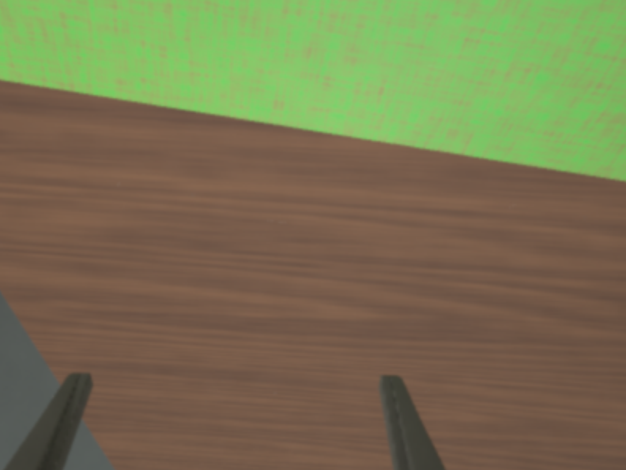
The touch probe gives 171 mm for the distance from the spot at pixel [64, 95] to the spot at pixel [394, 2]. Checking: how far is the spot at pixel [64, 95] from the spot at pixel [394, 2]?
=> 171 mm.
